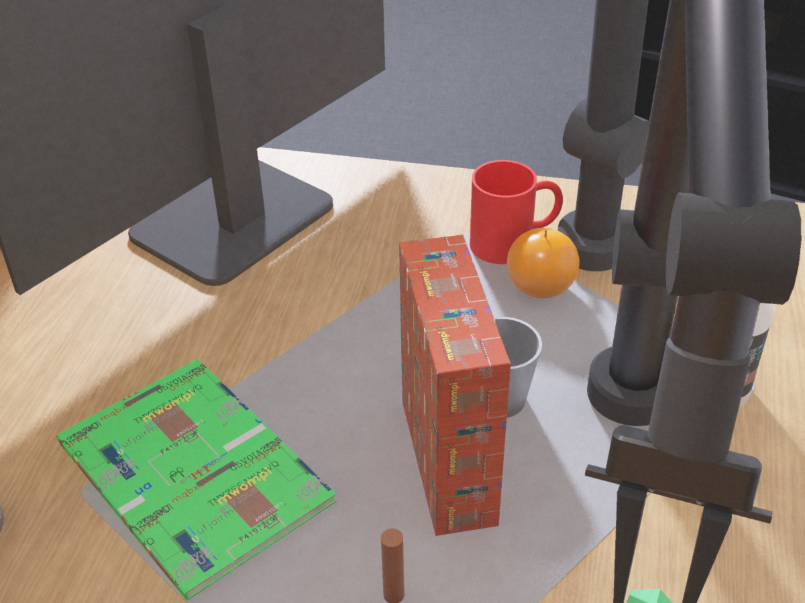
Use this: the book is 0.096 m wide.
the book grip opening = 0.096 m
